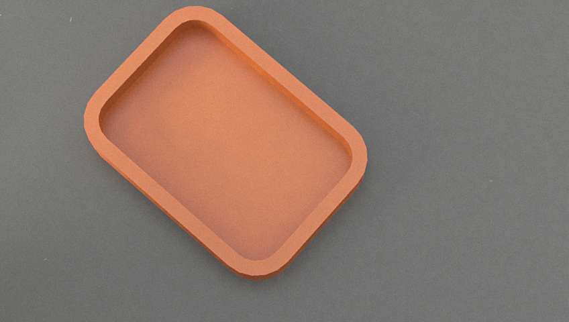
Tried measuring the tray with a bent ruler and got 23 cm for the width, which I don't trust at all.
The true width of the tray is 12 cm.
